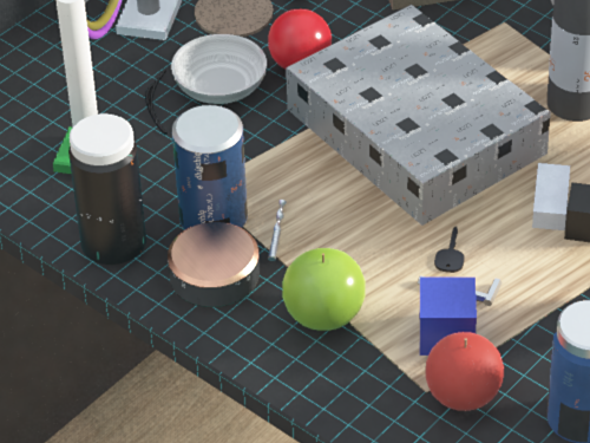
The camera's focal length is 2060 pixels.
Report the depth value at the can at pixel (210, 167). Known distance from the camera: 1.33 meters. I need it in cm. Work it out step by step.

Distance ≈ 133.0 cm (given)
So the depth is 133.0 cm.
